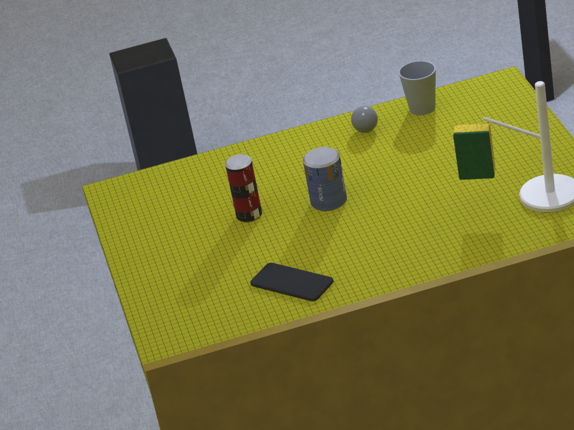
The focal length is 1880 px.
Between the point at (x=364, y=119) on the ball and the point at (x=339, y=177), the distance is 0.8 ft.
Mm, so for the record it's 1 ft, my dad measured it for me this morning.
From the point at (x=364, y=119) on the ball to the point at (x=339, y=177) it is 1 ft.
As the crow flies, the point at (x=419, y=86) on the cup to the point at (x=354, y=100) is 6.4 ft.
